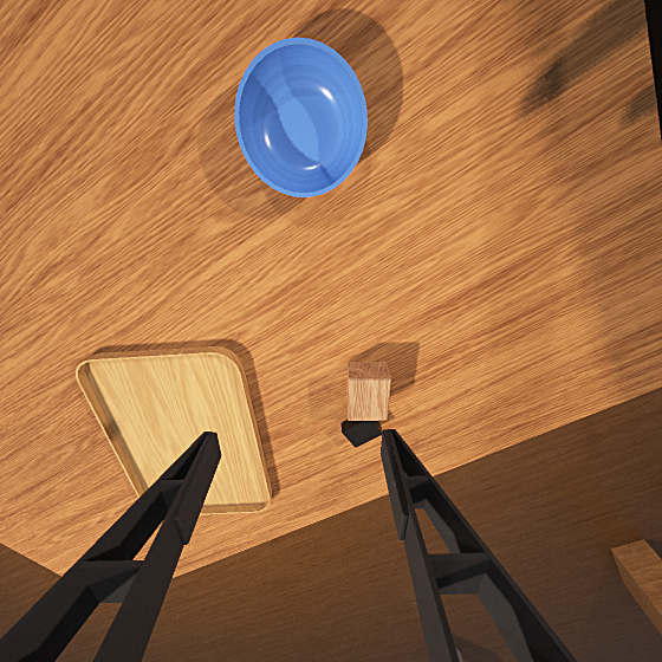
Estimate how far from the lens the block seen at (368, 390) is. The camera depth at the block seen at (368, 390) is 28.7 centimeters.
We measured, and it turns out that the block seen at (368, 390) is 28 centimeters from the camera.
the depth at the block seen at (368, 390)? The z-distance from the camera to the block seen at (368, 390) is 28 centimeters.
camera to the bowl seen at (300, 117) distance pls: The bowl seen at (300, 117) has a depth from the camera of 21.2 centimeters.
